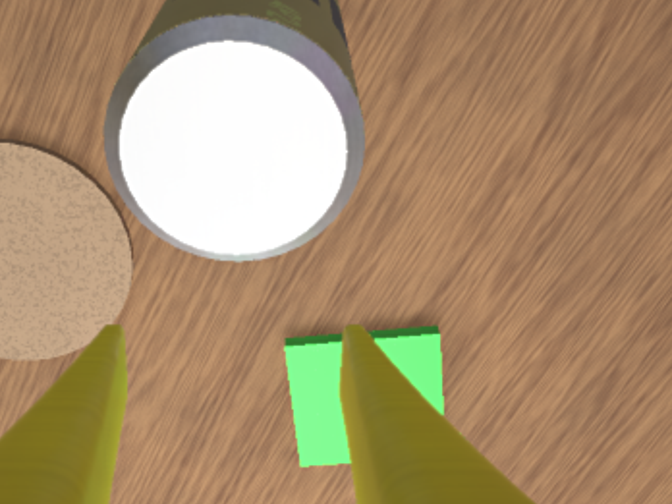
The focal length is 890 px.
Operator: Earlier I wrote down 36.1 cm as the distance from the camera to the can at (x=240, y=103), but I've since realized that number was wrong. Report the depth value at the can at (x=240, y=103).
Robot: Roughly 17.1 cm.
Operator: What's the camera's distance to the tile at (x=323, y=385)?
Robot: Roughly 35.9 cm.
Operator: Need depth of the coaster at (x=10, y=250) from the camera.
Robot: Roughly 32.8 cm.
